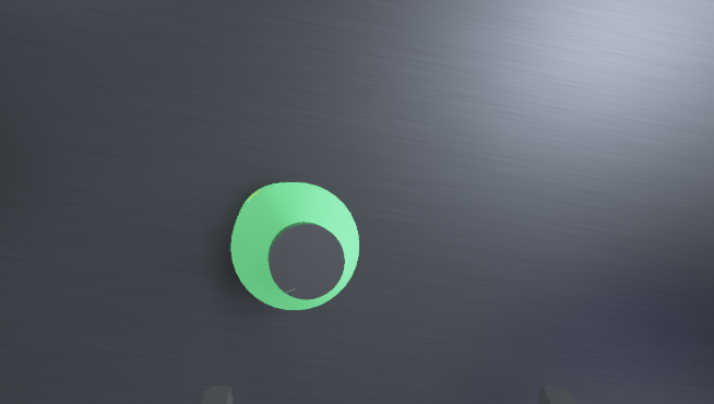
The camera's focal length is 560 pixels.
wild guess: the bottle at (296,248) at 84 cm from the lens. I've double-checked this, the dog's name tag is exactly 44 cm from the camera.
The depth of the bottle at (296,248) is 22 cm.
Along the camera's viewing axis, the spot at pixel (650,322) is 45 cm out.
